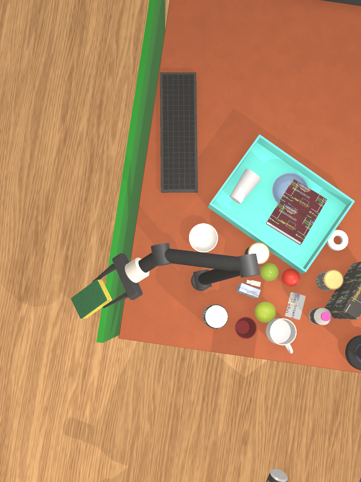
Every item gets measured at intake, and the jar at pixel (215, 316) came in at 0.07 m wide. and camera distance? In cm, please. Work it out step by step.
Actual size ≈ 7.0 cm (as stated)
Edges: (202, 316), (227, 316)
Apparent size = 227 - 202 = 25 px
Focal length ≈ 650 px
Distance = focal length · actual size / apparent size = 650 · 7.0 / 25 = 182.0 cm
